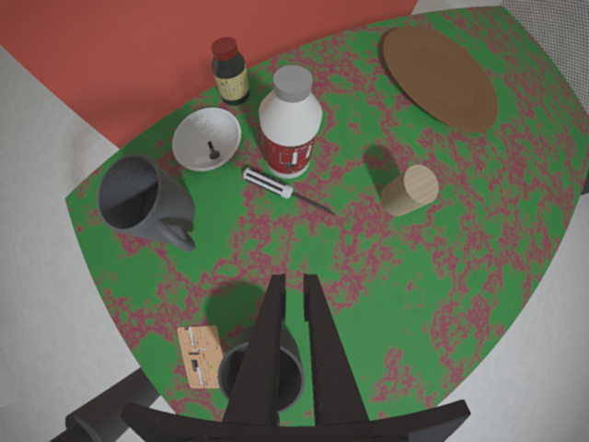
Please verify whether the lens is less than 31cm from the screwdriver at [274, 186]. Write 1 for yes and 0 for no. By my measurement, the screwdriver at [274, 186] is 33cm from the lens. 0
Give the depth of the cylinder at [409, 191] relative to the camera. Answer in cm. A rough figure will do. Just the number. 28
